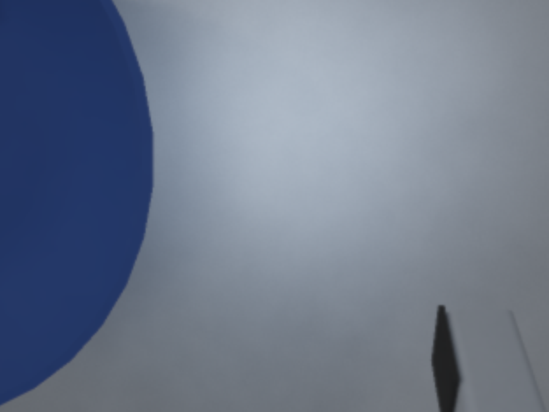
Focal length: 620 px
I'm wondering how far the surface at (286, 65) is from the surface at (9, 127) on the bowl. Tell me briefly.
From the surface at (9, 127) on the bowl to the surface at (286, 65) it is 9.2 cm.

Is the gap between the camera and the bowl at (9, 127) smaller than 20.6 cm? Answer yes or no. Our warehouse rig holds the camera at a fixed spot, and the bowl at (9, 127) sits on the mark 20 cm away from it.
Yes.

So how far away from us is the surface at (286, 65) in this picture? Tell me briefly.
The camera is separated from the surface at (286, 65) by 18.6 cm.

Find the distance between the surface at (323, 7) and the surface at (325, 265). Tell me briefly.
The 3D distance between the surface at (323, 7) and the surface at (325, 265) comes to 7.8 cm.

